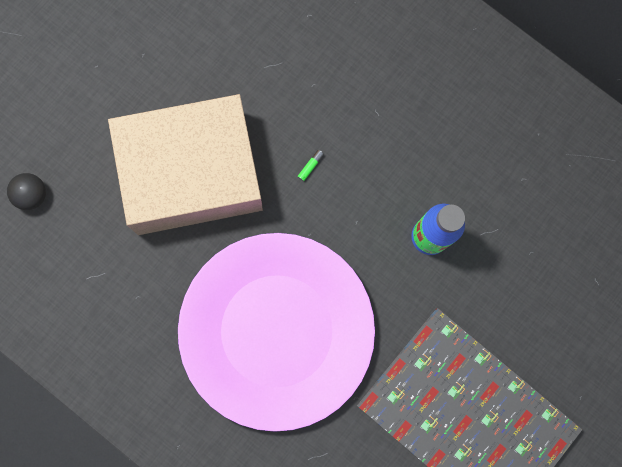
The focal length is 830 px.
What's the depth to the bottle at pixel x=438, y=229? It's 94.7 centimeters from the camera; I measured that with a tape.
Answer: 94.7 centimeters.
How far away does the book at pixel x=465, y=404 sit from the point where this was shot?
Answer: 102.3 centimeters.
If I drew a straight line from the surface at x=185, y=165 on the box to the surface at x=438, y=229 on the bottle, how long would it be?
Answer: 30.9 centimeters.
